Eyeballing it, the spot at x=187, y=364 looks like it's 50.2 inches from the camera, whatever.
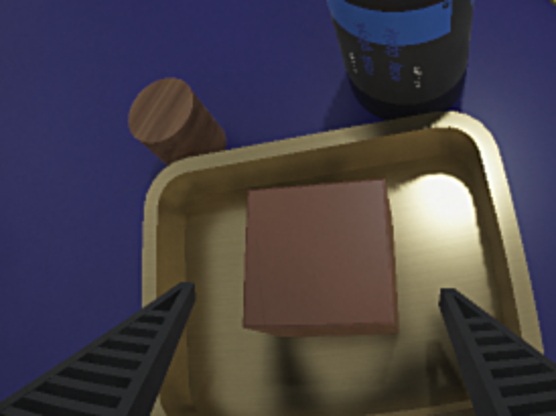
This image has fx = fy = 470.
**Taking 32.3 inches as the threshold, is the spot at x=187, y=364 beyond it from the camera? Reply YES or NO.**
NO

